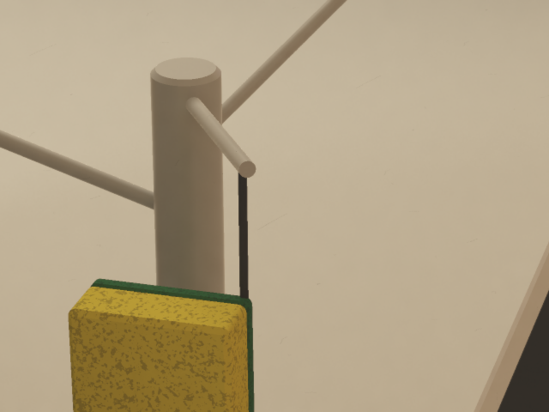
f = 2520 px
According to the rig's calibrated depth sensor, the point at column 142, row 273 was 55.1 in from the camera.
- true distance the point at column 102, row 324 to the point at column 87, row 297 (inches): 0.6
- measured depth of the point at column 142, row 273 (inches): 55.1
